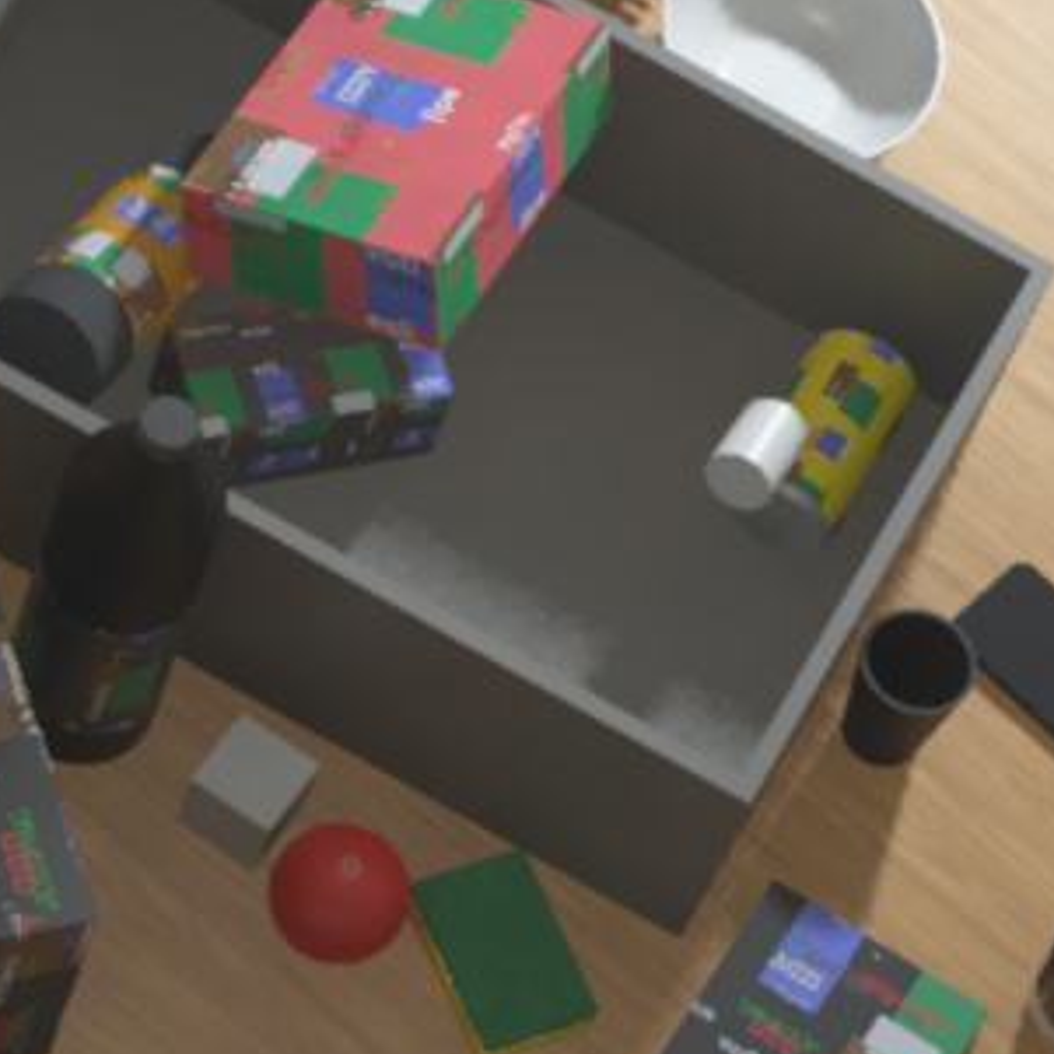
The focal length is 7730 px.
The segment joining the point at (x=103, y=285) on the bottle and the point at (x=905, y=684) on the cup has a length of 0.51 m.
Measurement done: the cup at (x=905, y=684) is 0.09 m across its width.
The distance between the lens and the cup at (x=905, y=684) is 4.5 m.
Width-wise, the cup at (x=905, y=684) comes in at 0.09 m.
